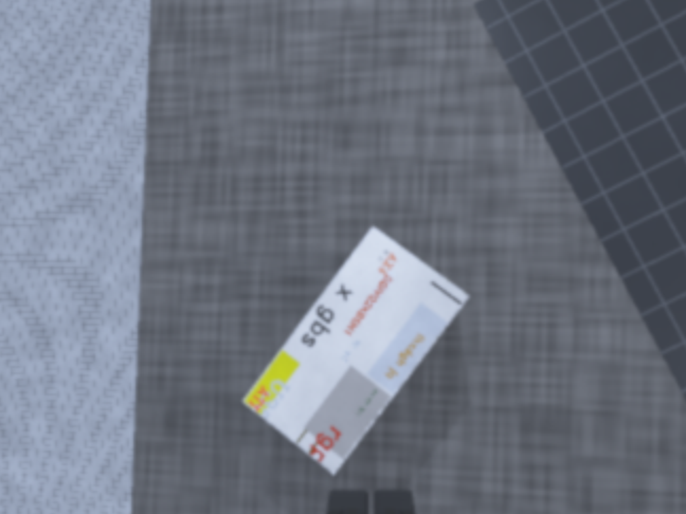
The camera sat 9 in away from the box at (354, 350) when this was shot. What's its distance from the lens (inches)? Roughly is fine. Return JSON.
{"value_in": 9}
